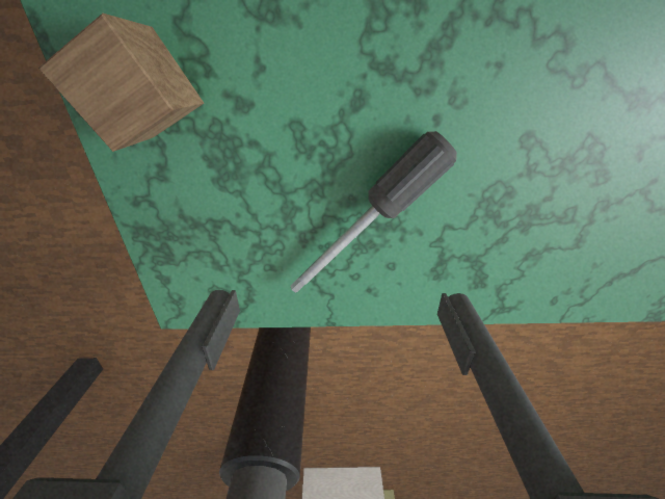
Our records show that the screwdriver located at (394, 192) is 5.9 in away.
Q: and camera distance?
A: 5.9 in.
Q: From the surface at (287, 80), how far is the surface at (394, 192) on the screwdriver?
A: 3 in.
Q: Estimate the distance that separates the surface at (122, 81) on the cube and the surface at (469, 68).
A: 6 in.
